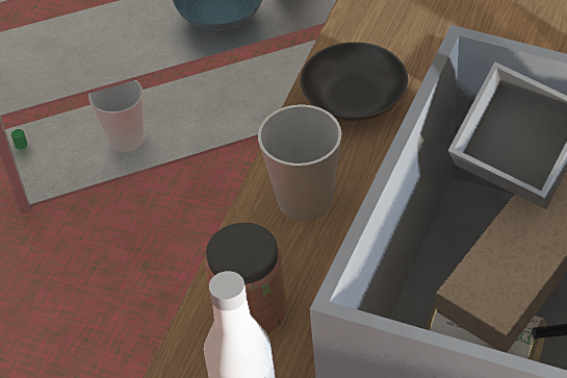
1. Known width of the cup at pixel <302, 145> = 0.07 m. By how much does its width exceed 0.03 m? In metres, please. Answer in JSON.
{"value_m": 0.04}
